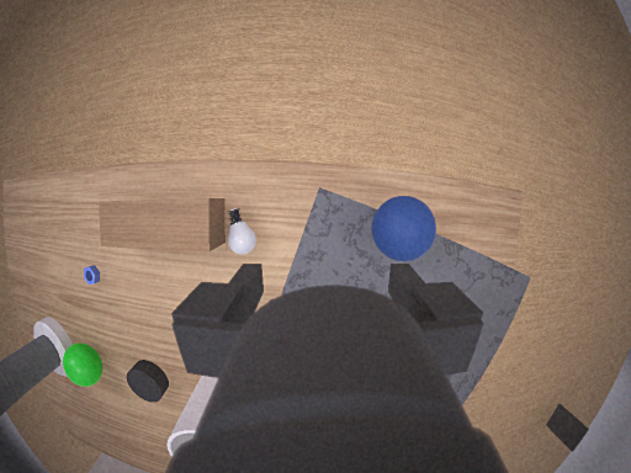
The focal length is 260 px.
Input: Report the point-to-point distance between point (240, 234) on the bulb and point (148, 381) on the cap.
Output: 206 mm
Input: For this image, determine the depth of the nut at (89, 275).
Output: 220 mm
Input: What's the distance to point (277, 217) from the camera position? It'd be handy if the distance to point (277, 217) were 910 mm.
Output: 225 mm
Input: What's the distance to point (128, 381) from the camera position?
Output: 220 mm
